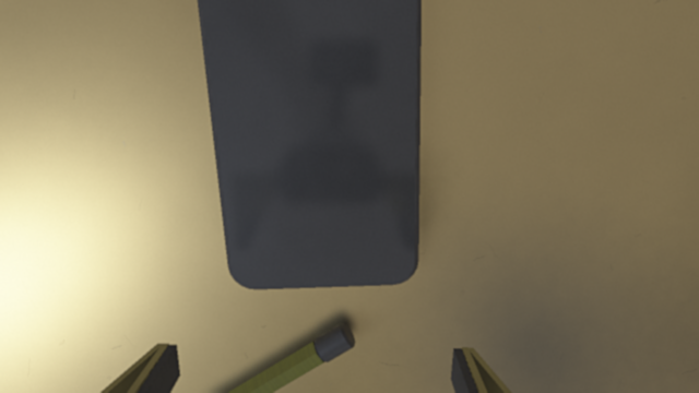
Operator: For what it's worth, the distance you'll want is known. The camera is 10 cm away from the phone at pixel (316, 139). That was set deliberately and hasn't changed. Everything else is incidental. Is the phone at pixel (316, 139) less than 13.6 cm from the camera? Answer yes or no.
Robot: yes
